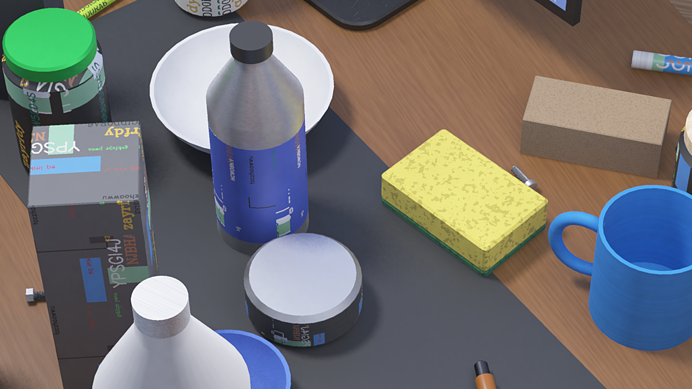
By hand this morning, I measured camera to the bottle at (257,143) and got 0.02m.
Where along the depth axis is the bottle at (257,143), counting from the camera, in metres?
About 1.36m, going by the photo. Is 0.02m a typo?
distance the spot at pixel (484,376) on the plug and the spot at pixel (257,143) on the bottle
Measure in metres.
around 0.23m
